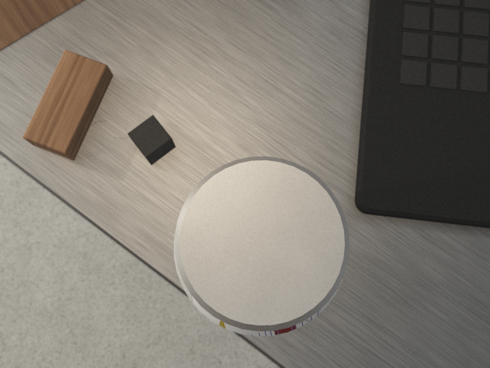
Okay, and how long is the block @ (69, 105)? About 6 cm.
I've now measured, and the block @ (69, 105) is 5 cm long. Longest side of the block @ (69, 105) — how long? 5 cm.
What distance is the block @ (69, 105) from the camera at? About 27 cm.
